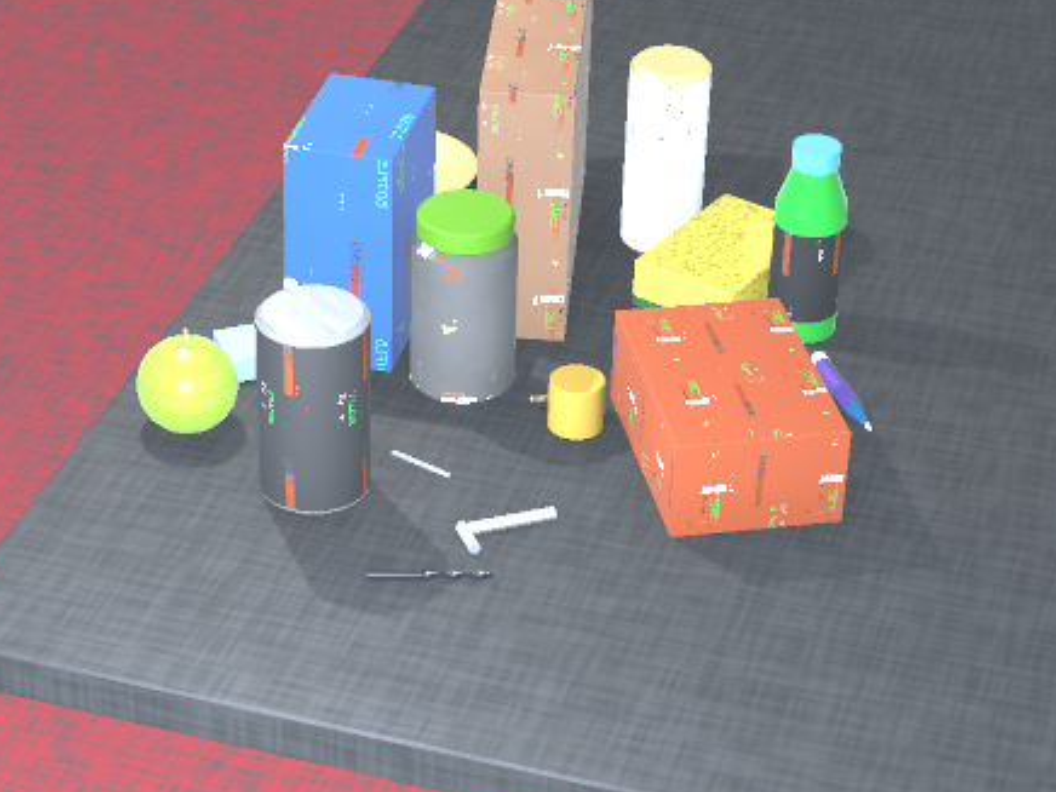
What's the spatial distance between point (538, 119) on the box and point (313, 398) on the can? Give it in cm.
25 cm
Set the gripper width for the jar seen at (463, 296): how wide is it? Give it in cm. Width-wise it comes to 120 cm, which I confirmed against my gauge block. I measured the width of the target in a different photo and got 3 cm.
I think there's been a mix-up: it looks like 6 cm, not 120 cm.
